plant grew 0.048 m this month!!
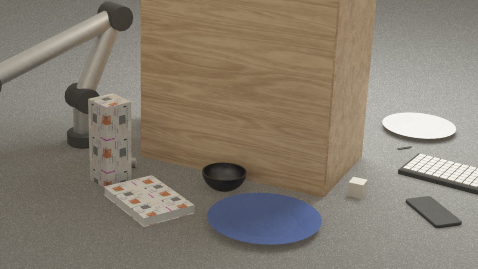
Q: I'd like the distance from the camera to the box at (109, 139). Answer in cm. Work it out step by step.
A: Real size ≈ 9.8 cm
Opposite edges: (89, 140), (131, 140)
Size in the image = 131 - 89 = 42 px
Focal length ≈ 910 px
Distance = focal length · real size / size in the image = 910 · 9.8 / 42 = 212.3 cm
